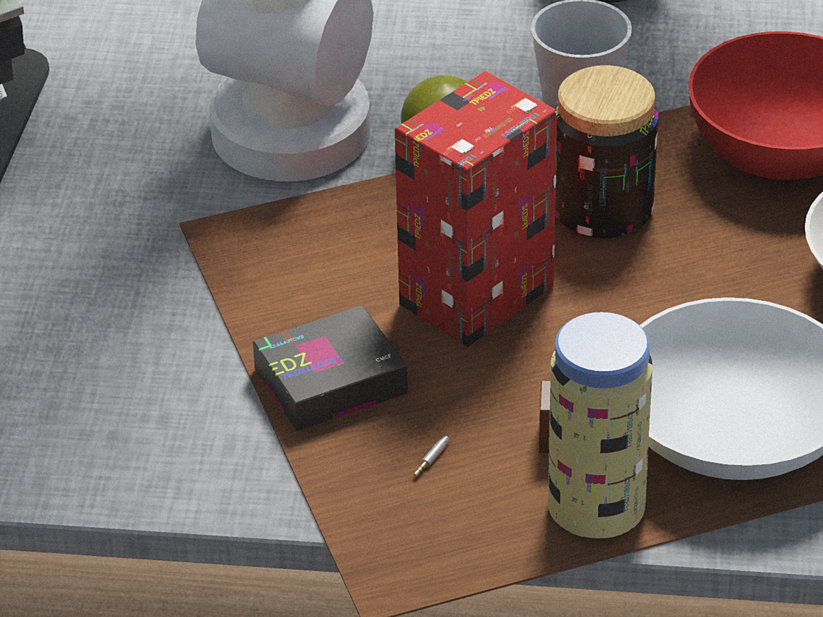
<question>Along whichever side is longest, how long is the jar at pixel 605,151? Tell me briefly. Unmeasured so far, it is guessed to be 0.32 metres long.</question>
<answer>About 0.13 metres.</answer>
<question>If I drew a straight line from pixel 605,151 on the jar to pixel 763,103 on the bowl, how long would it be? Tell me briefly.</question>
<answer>Straight line: 0.22 metres.</answer>
